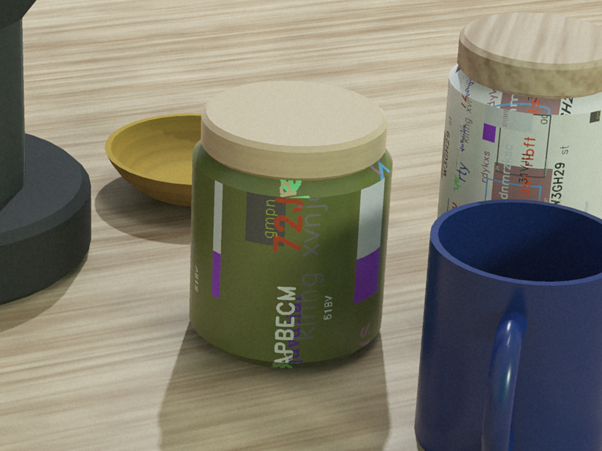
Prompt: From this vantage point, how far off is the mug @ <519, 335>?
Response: Approximately 25.3 inches.

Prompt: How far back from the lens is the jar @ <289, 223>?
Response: Close to 28.6 inches.

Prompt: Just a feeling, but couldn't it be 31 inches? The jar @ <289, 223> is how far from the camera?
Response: It's roughly 28.6 inches from the lens.

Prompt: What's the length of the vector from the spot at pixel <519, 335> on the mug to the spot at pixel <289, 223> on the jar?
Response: 4.9 inches

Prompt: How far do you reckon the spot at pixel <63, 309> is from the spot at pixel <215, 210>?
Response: Straight line: 4 inches.

